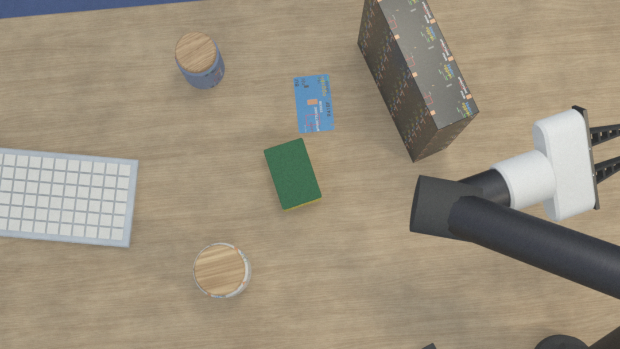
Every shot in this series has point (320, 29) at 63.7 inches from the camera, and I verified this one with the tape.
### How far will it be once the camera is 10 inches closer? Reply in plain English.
Going by the figure you gave, it's 53.7 inches.

